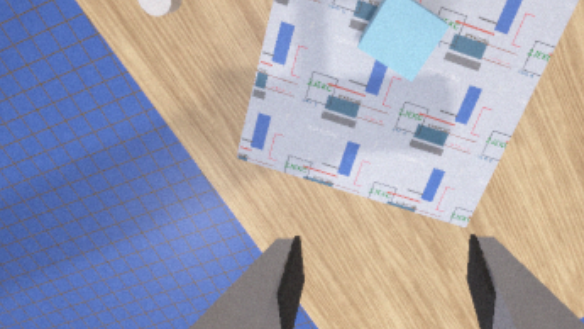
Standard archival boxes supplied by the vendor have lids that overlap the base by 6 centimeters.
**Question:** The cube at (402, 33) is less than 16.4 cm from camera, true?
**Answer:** no

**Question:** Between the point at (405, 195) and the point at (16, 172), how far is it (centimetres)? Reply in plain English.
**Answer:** Close to 27.9 cm.

